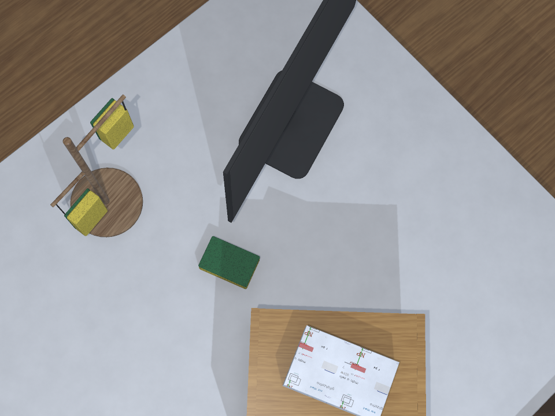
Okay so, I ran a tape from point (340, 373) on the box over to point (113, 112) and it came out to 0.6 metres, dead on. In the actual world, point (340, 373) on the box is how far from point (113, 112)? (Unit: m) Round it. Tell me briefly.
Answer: I get 0.6 metres.
